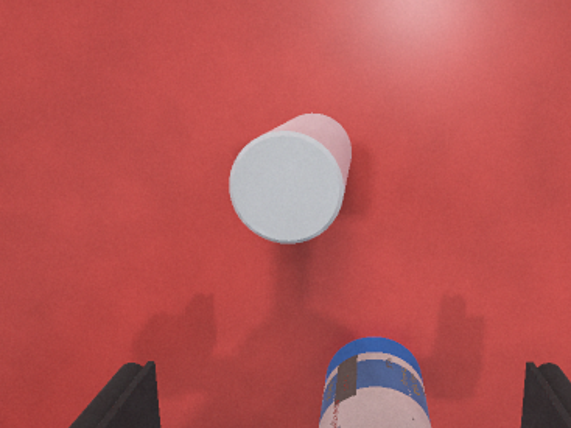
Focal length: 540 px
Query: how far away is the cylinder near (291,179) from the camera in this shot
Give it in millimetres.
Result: about 151 mm
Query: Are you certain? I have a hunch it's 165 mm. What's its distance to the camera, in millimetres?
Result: about 151 mm
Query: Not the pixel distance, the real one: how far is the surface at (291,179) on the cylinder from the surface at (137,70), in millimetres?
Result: about 114 mm
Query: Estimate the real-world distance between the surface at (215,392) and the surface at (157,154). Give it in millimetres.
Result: about 116 mm
